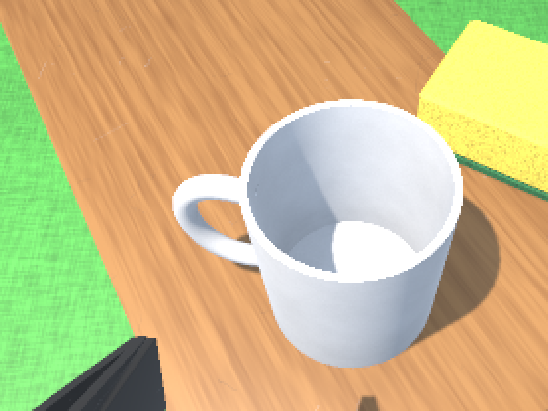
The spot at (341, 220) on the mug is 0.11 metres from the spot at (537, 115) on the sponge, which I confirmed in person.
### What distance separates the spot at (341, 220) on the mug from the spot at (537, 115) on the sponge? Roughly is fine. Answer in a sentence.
No need to estimate: it's 0.11 metres.

